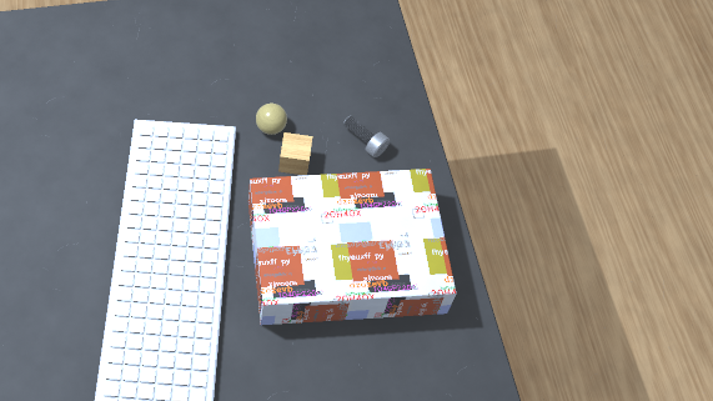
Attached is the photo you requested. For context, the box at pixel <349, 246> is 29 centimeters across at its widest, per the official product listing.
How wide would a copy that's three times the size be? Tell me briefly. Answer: Going by the figure you gave, it's 87 centimeters.
